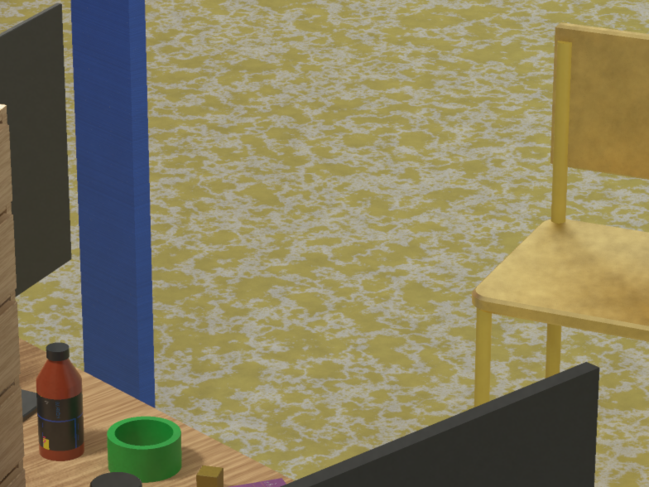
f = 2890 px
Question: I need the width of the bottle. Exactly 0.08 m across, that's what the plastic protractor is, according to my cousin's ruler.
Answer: Close to 0.06 m.

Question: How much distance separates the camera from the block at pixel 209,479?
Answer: About 3.66 m from the camera.

